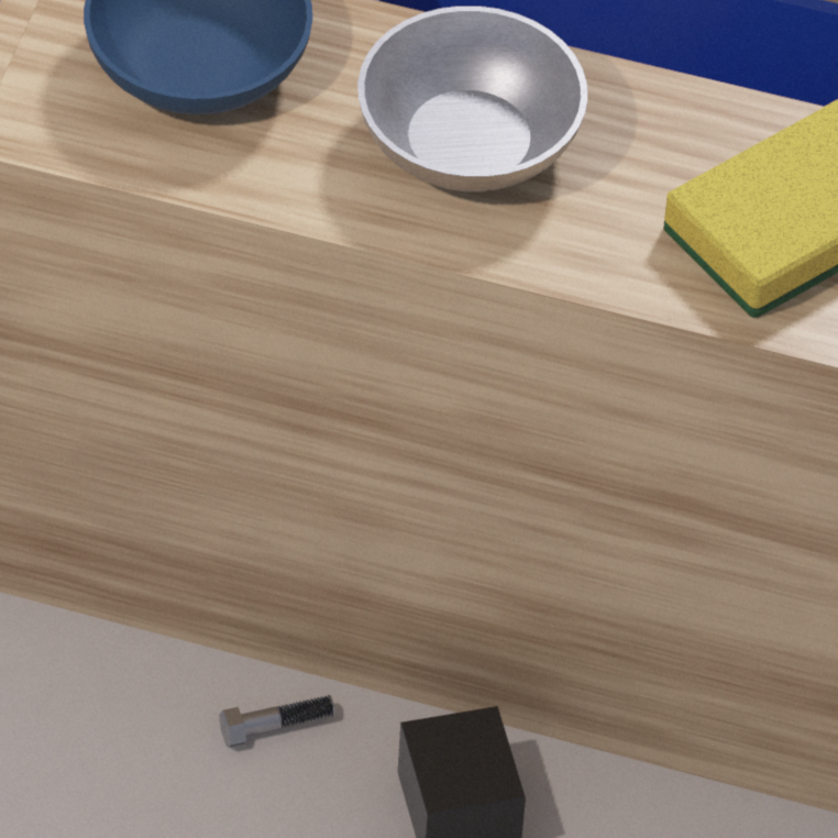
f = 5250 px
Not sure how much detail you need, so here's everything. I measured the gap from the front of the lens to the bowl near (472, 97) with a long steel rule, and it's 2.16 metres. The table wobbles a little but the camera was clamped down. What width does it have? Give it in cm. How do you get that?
Depth ≈ 216.0 cm (given)
Edge pixels: (359, 98), (586, 98)
Size in the image = 586 - 359 = 227 px
Actual size = depth * size in the image / focal length = 216.0 * 227 / 5250 = 9.3 cm
